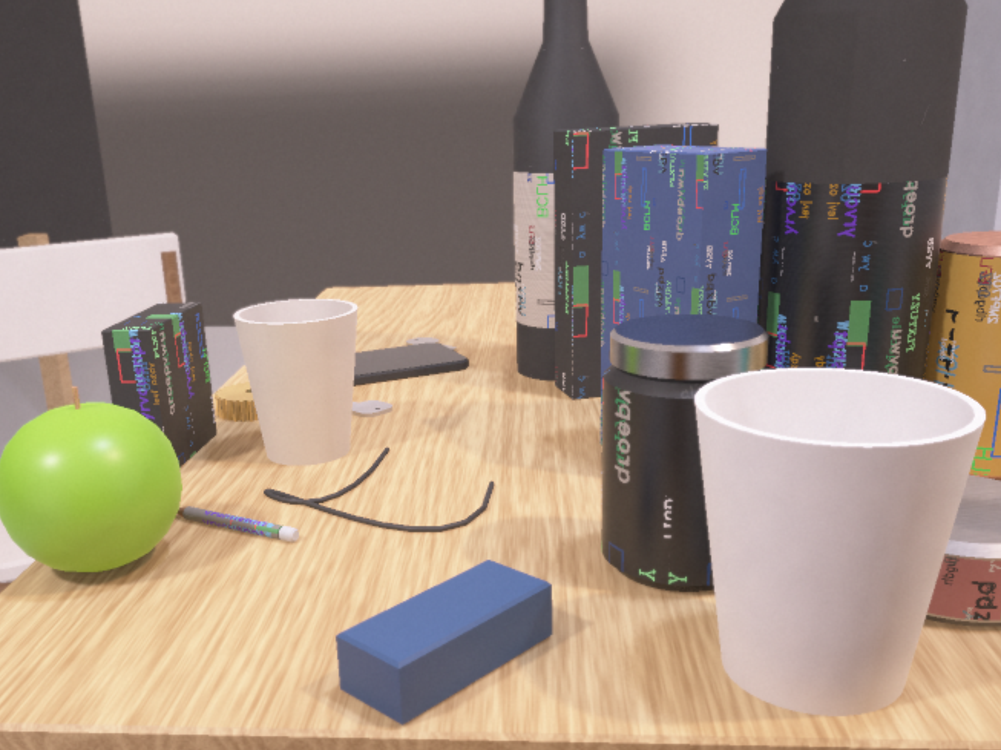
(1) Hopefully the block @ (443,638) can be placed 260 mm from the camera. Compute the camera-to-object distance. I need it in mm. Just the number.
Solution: 350
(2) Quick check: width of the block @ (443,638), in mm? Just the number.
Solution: 38
